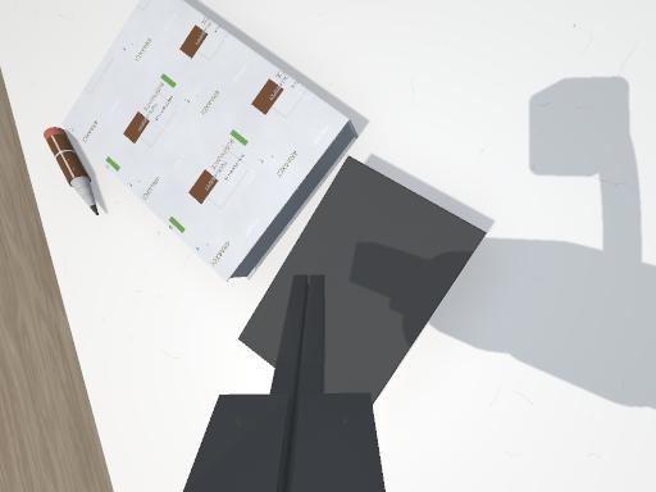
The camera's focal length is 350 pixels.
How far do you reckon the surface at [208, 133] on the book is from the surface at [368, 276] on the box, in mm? About 139 mm
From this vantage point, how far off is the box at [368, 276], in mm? About 191 mm
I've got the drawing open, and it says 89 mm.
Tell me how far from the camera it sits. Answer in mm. 89 mm
